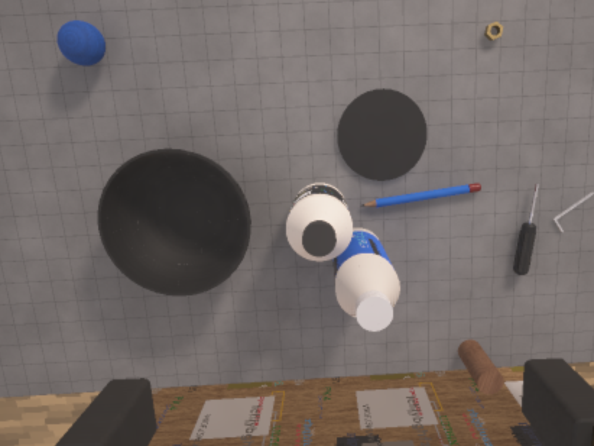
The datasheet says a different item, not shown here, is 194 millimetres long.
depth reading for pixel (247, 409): 965 millimetres
